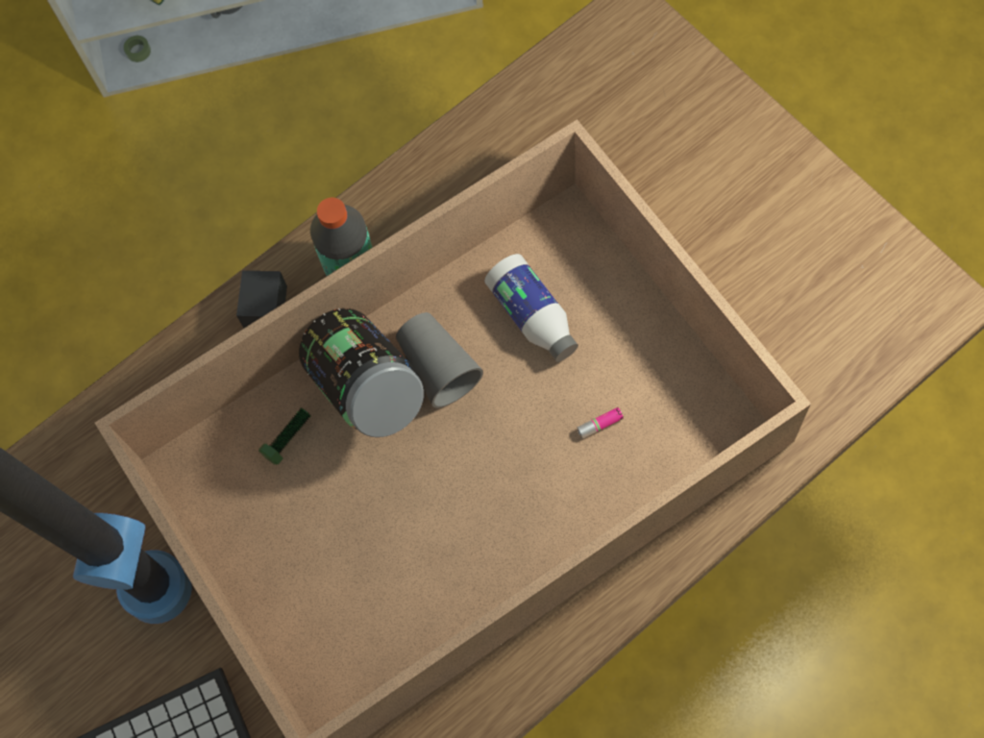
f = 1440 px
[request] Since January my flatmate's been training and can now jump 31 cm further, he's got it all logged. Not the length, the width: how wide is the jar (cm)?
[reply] 9
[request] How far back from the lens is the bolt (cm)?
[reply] 155
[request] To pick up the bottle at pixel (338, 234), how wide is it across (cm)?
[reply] 6
